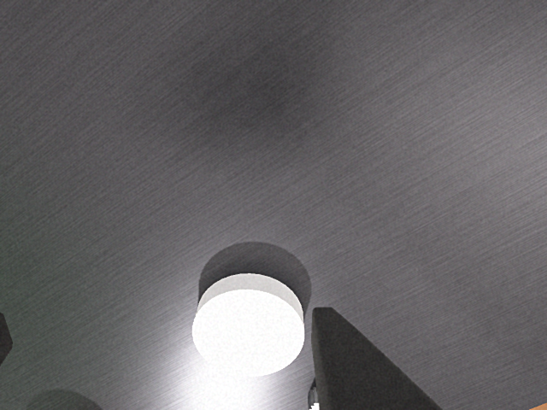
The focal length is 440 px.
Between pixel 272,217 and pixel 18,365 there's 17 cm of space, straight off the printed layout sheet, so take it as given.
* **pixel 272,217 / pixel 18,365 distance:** 17 cm
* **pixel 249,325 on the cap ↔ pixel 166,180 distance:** 8 cm
